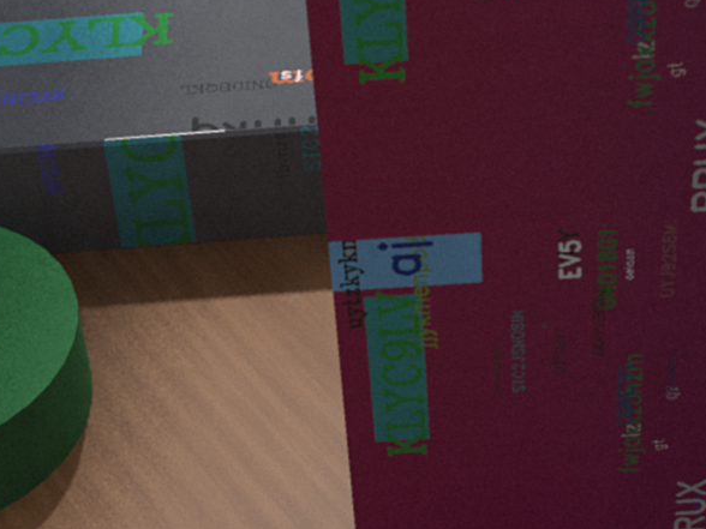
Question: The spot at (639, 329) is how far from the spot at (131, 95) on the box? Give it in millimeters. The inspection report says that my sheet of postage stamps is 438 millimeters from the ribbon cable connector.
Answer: 174 millimeters

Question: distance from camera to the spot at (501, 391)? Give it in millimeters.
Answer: 267 millimeters

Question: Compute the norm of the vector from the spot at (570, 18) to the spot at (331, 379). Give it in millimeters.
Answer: 169 millimeters

